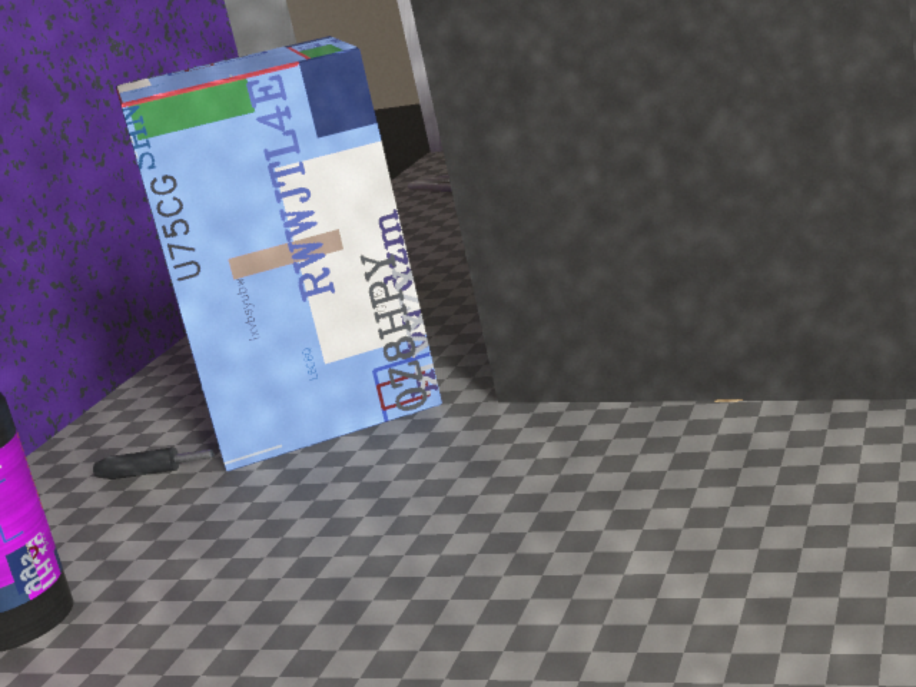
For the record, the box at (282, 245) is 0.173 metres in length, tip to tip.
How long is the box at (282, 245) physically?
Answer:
0.173 metres
